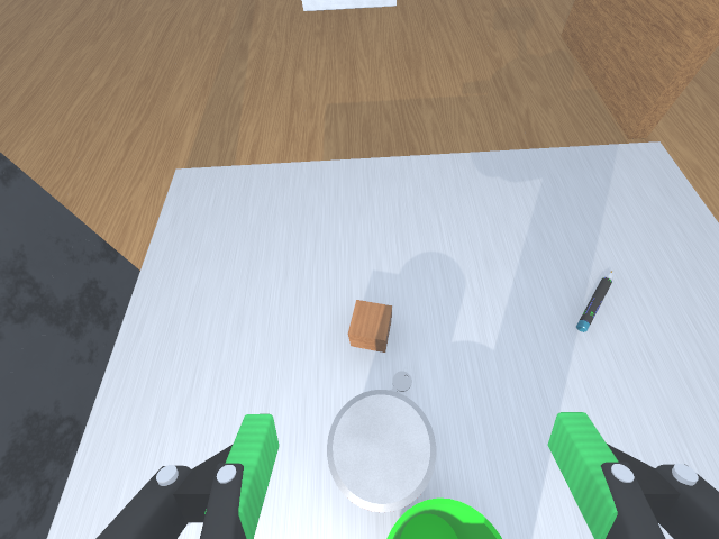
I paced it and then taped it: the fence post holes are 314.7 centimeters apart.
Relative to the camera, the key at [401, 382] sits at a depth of 33.7 centimeters.
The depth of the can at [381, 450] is 20.3 centimeters.
